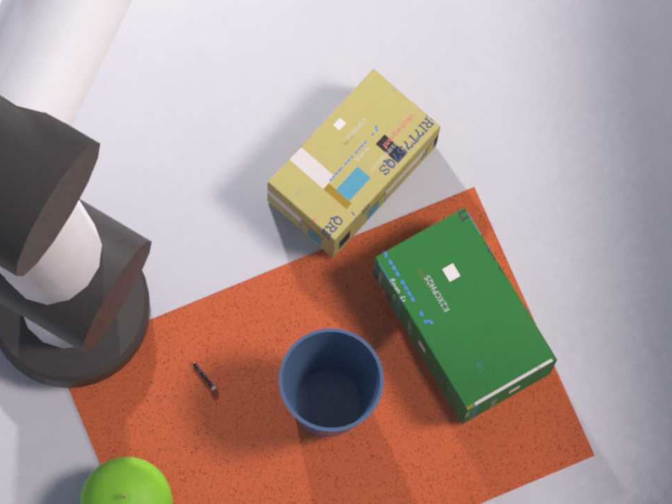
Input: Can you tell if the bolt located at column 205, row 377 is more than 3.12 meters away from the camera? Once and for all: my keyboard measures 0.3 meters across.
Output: no
